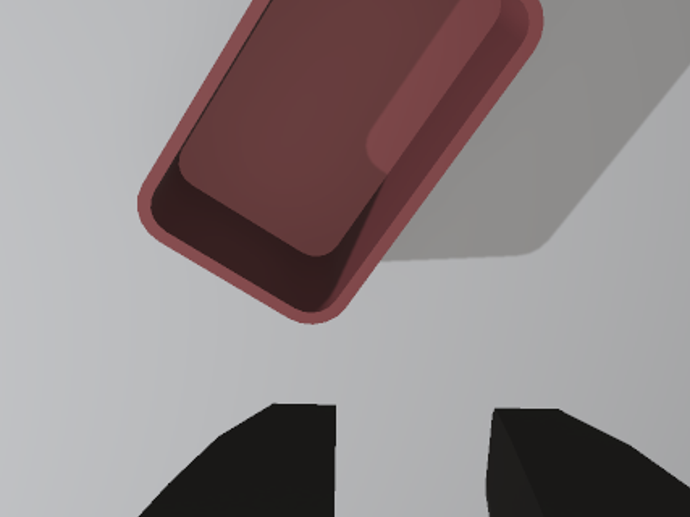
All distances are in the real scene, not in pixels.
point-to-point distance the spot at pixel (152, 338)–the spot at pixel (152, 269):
1.6 in.
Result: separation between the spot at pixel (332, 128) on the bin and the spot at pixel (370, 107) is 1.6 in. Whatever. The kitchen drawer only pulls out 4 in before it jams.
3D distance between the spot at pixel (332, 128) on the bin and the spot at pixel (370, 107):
1.6 in.
